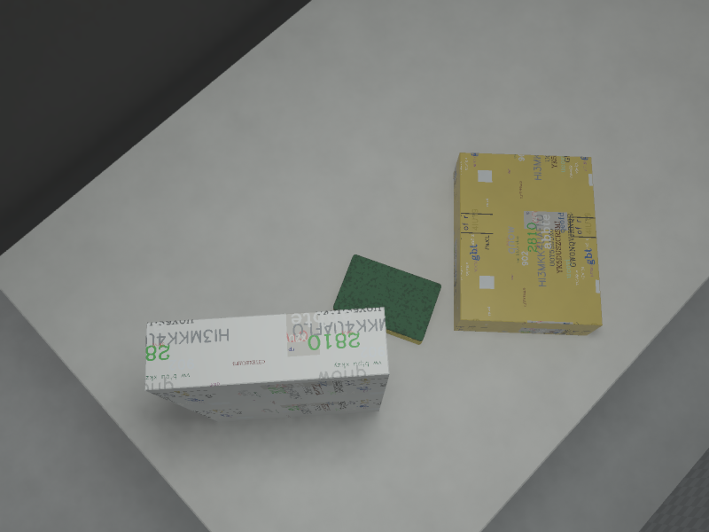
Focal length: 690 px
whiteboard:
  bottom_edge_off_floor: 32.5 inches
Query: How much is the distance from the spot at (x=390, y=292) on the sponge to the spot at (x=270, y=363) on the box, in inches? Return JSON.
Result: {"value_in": 12.5}
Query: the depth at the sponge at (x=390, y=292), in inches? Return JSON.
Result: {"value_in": 32.9}
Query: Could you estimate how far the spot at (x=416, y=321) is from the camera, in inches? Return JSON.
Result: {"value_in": 32.5}
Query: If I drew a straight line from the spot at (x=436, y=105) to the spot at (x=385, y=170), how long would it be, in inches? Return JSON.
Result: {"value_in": 4.7}
